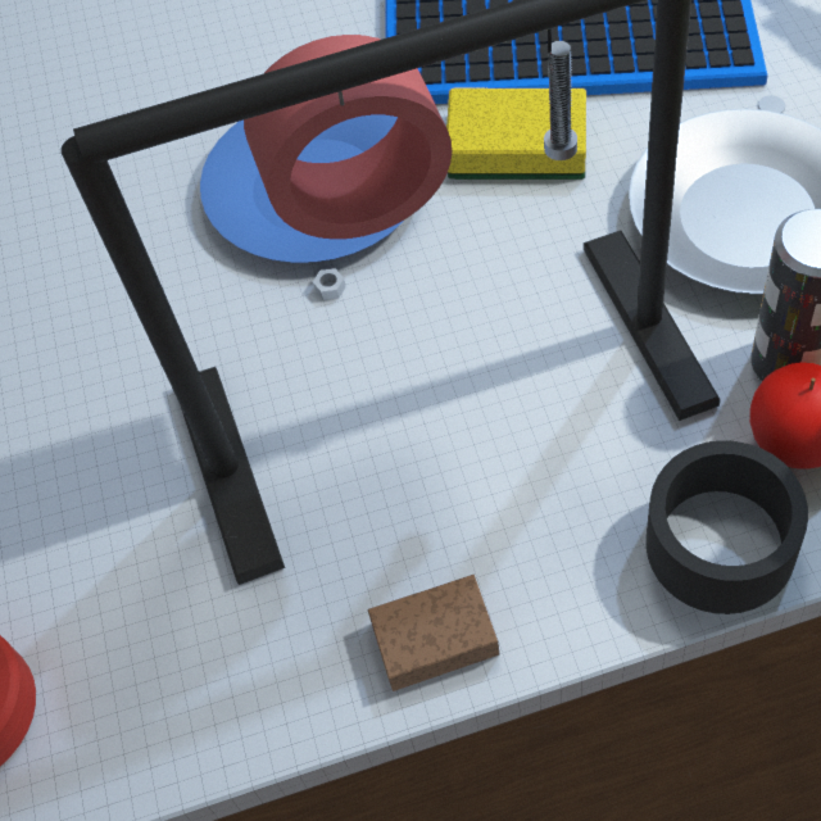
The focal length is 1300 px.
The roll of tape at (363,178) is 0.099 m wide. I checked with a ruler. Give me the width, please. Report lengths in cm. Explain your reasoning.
Real size ~ 9.9 cm (as stated)
So the width is 9.9 cm.
